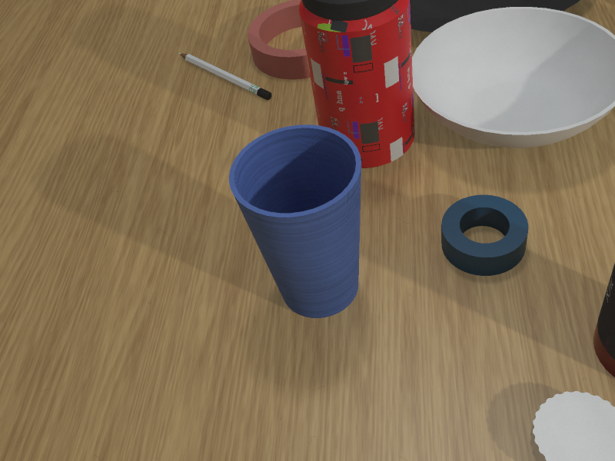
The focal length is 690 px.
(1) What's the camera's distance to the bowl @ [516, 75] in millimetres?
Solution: 575 mm.
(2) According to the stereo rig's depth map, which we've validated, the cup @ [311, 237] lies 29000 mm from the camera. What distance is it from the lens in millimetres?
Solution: 29000 mm can't be right. It looks like about 375 mm.
